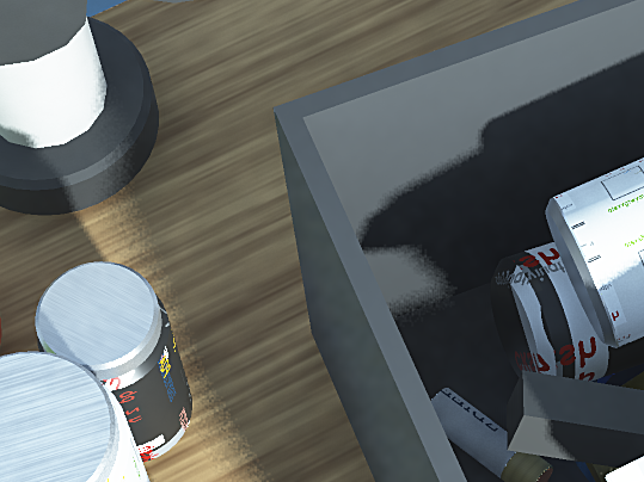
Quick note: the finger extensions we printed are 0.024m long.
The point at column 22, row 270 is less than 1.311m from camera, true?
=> Yes.
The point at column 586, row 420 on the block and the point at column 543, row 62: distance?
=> Somewhere around 0.174m.
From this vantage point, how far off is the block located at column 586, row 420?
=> Estimated at 0.868m.
